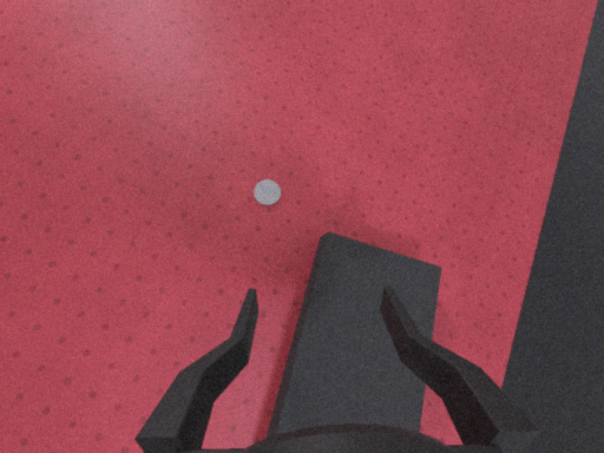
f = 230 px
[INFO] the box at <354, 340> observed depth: 6.1 inches
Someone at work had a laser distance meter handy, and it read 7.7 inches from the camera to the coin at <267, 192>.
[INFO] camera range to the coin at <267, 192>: 7.7 inches
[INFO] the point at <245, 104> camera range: 8.3 inches
